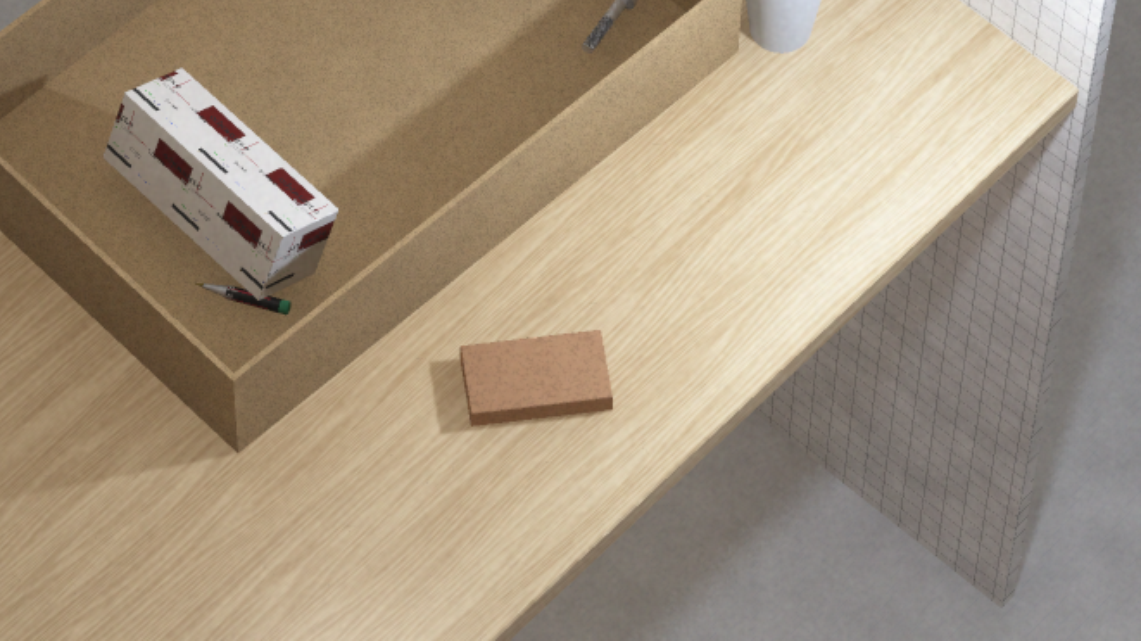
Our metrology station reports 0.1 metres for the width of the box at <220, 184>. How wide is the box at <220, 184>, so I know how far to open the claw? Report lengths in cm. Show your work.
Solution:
Actual size: about 10.0 cm (given)
Answer: 10.0 cm
